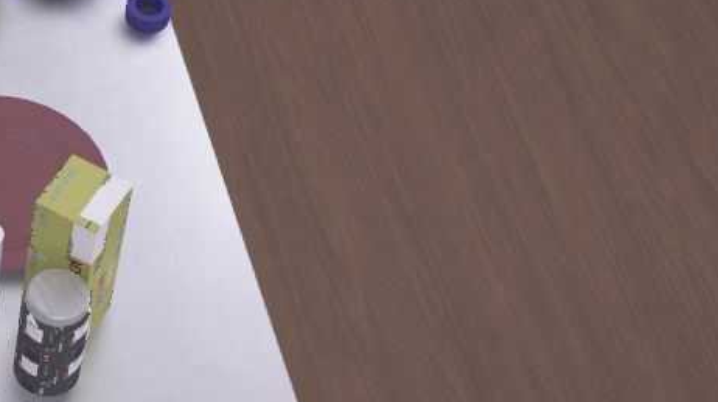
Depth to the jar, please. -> 6.8 ft
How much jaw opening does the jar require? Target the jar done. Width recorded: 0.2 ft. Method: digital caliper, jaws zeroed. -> 0.2 ft
